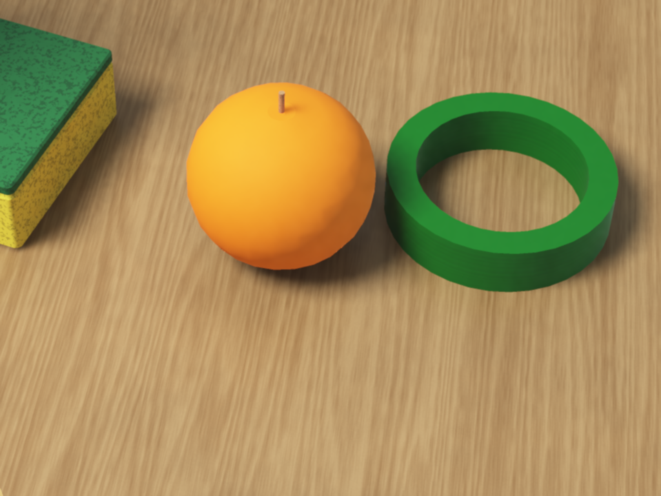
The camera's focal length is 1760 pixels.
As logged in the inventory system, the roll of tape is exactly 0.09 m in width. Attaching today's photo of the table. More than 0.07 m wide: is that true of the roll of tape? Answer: Yes
